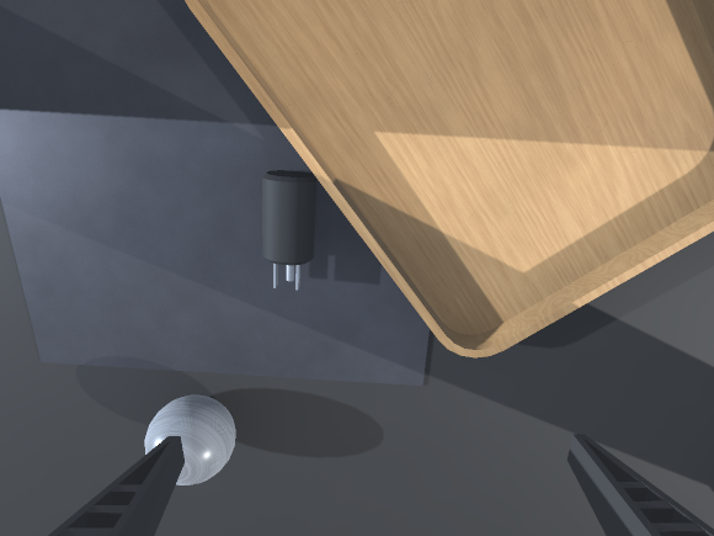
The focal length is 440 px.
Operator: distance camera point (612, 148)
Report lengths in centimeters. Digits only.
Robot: 23.6
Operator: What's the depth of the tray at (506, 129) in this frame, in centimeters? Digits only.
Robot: 23.5
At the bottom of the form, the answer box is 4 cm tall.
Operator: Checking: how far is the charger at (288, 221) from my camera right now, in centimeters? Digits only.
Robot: 23.3
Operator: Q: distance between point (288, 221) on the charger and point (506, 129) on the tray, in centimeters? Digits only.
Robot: 12.5
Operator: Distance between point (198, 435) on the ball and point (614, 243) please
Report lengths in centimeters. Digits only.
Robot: 27
